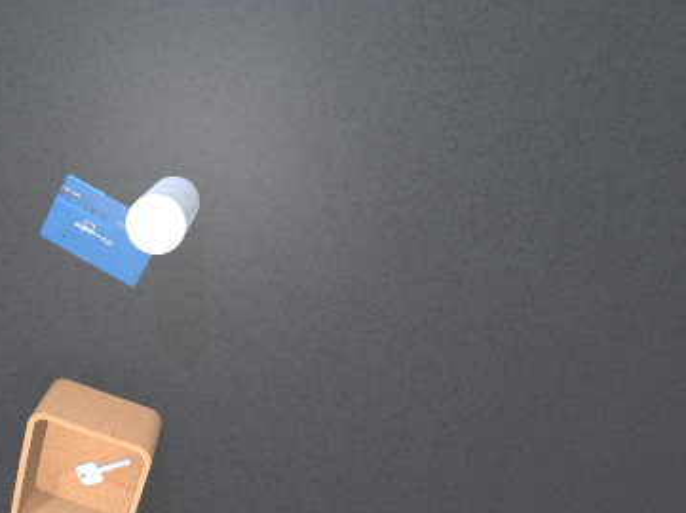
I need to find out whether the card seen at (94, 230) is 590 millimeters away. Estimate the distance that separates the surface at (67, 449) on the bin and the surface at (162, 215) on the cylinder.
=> 259 millimeters
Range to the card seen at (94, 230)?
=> 457 millimeters
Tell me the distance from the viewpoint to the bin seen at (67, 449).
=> 498 millimeters
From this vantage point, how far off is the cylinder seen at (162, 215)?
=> 377 millimeters
